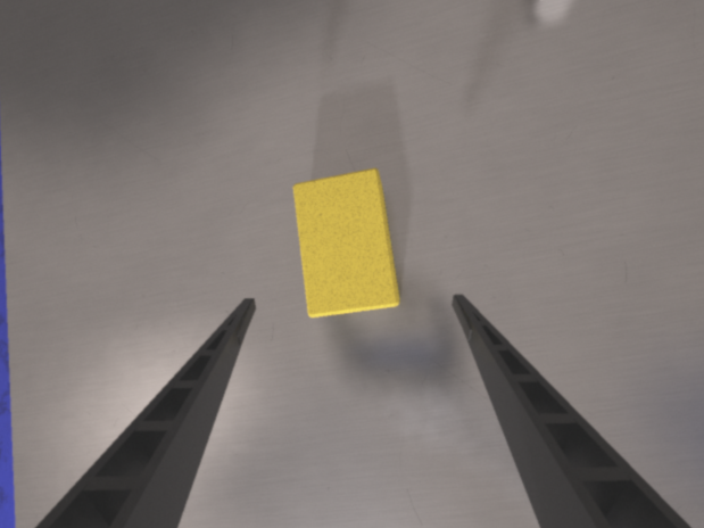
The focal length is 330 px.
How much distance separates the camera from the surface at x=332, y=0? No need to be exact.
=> 29 centimeters.
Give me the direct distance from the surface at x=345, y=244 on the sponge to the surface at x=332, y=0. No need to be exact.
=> 23 centimeters.
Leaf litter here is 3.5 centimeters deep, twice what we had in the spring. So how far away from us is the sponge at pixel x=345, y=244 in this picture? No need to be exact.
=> 22 centimeters.
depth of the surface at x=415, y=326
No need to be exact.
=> 25 centimeters.
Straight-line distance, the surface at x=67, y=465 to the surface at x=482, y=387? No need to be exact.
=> 35 centimeters.
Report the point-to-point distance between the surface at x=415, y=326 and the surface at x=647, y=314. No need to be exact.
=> 16 centimeters.
